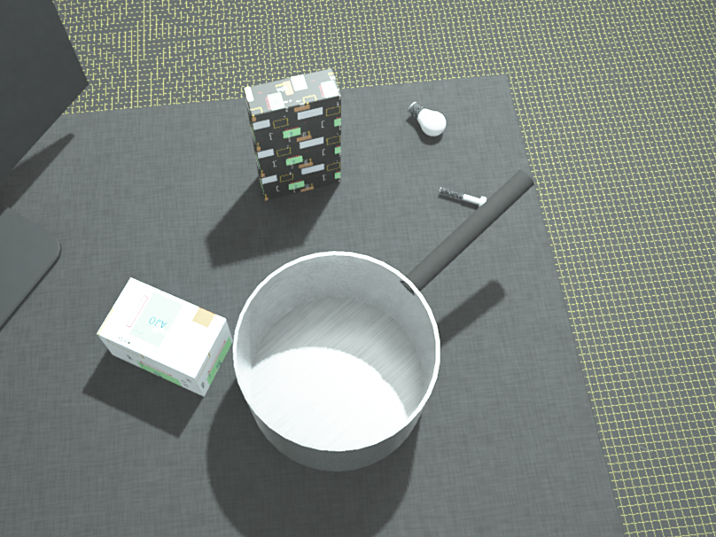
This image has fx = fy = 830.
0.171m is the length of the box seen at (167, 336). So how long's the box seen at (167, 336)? 0.171m
